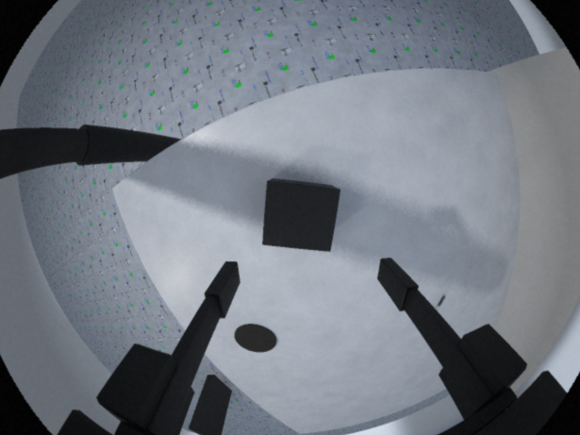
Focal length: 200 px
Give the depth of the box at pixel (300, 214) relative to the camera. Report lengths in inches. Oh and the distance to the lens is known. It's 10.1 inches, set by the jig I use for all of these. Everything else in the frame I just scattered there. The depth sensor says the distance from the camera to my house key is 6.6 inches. 10.1 inches
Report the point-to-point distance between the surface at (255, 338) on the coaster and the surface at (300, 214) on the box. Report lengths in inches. roughly 12.6 inches
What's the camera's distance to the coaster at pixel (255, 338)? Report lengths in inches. roughly 15.4 inches
